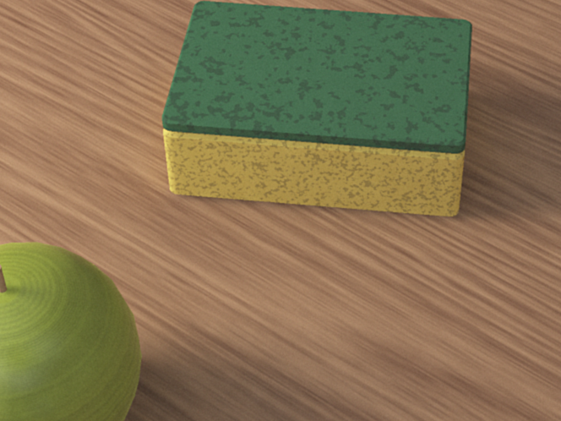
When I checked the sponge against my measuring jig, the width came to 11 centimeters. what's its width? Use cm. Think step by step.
Real span = 11.0 cm (as stated)
No estimate is needed, so the answer is 11.0 cm.
